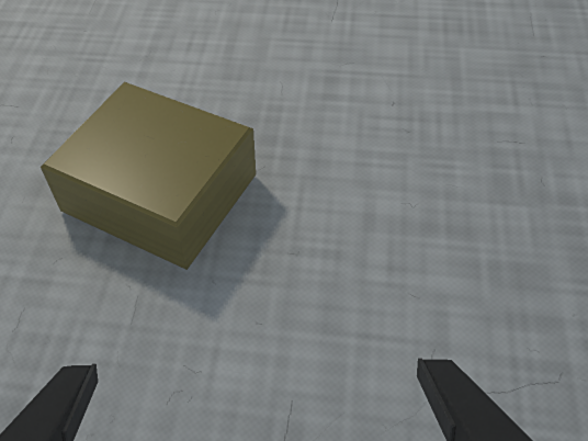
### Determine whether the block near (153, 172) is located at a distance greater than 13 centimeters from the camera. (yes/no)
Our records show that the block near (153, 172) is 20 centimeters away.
yes

